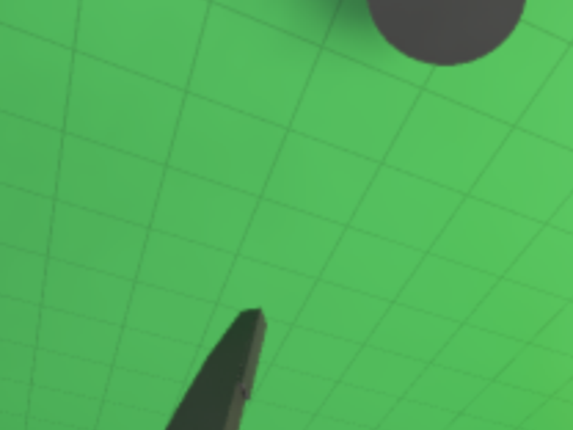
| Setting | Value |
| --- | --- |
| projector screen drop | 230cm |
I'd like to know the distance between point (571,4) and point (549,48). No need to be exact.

2cm

